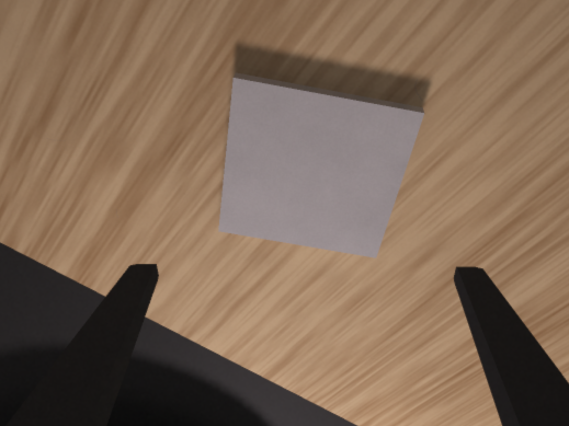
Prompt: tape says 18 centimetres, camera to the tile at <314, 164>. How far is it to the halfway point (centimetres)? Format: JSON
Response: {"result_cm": 9}

